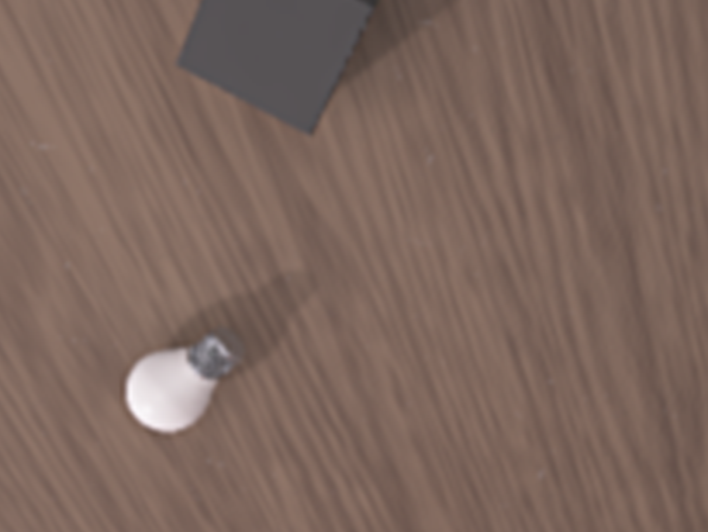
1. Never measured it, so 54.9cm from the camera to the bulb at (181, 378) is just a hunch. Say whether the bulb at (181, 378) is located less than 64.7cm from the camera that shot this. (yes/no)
Yes
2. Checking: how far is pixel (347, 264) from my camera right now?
About 43cm
